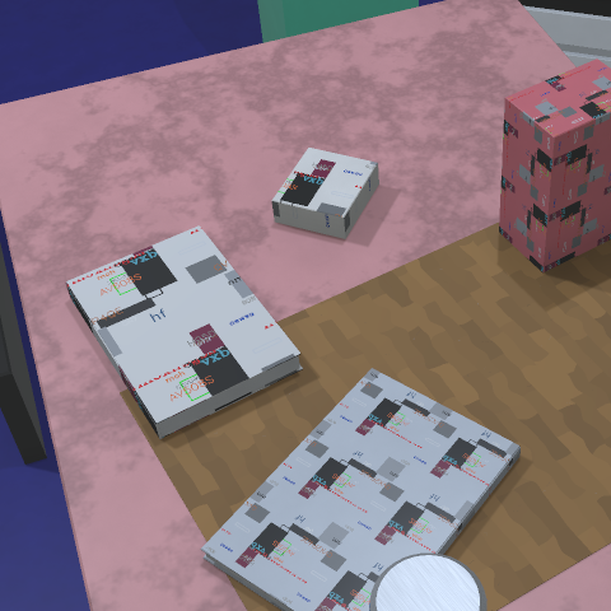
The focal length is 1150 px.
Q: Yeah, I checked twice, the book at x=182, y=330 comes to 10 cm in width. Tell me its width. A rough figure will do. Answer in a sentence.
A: The book at x=182, y=330 has a width of 10 cm.
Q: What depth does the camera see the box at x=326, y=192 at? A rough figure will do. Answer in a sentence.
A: The depth at the box at x=326, y=192 is 81 cm.
